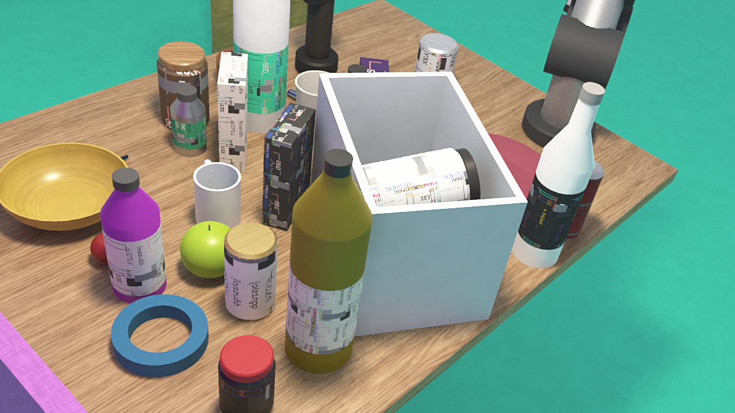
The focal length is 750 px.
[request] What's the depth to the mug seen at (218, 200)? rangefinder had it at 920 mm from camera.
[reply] 920 mm
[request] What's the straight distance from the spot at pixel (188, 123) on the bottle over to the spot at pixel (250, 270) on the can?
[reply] approx. 317 mm
